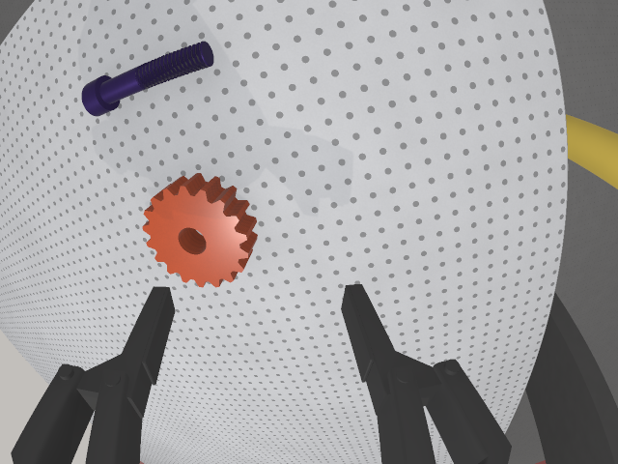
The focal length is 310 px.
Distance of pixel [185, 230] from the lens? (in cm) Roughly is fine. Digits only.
15
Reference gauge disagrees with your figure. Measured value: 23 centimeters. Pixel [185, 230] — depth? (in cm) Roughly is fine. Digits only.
23
